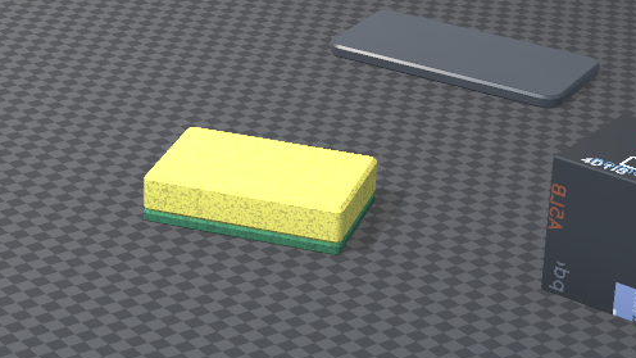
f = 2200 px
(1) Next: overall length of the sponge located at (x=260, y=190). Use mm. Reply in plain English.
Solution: 116 millimetres, roughly.
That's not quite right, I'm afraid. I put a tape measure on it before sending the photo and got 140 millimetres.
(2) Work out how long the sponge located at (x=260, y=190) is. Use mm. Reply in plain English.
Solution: According to the information above, 140 millimetres.
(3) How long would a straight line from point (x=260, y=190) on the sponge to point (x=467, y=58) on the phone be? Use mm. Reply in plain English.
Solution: I get 317 millimetres.
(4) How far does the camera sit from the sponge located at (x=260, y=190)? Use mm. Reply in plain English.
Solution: 1347 millimetres from the camera.
